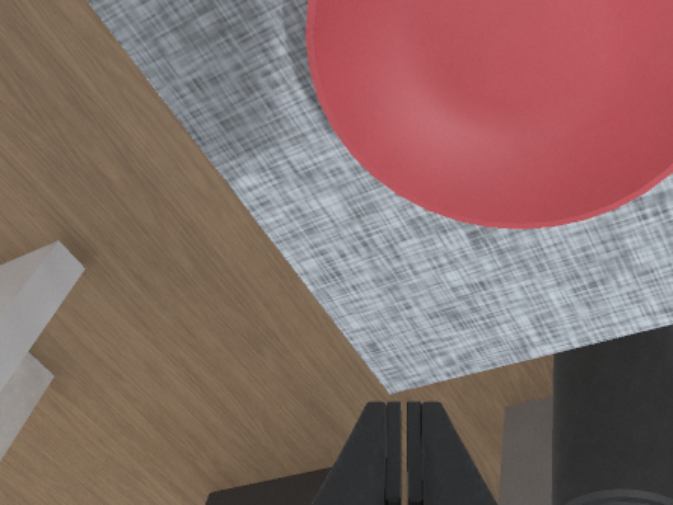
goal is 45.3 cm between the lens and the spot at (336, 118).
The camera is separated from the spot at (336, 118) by 32.6 cm.
